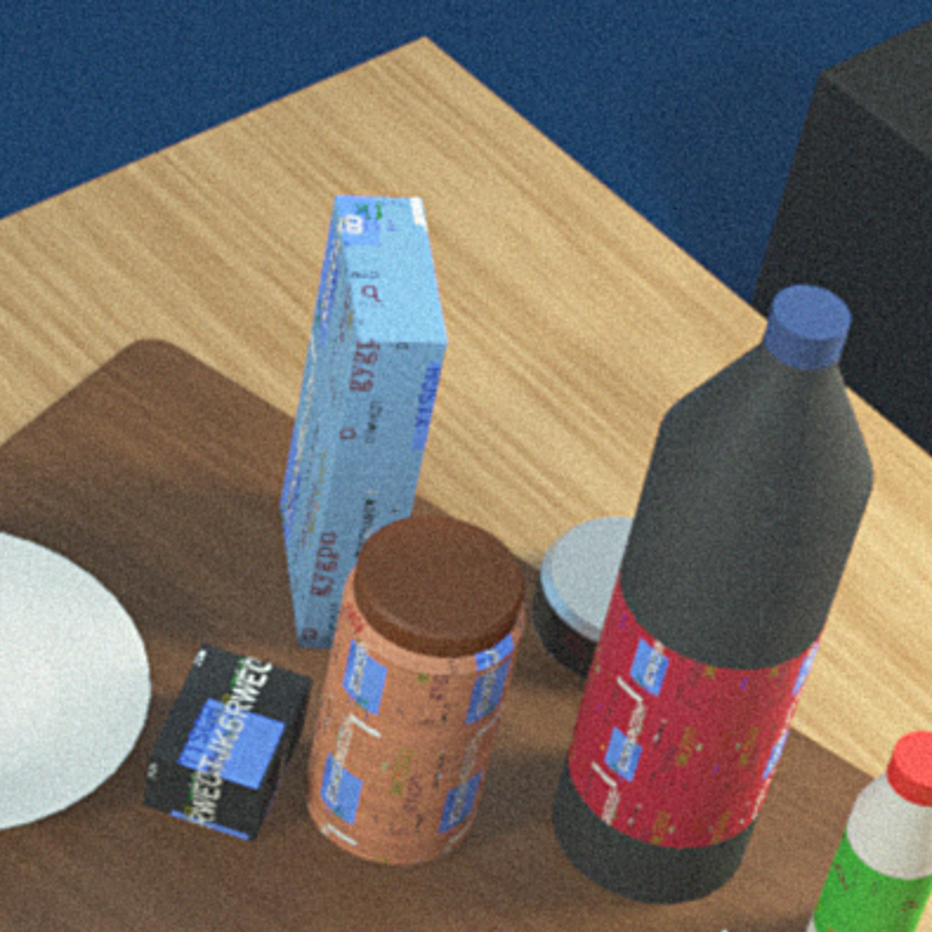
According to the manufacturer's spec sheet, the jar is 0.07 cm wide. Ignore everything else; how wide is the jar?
Roughly 0.07 m. The 0.07 cm figure must have the wrong number or unit.
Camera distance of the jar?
1.41 m
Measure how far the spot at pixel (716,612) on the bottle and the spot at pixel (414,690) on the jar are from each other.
0.13 m
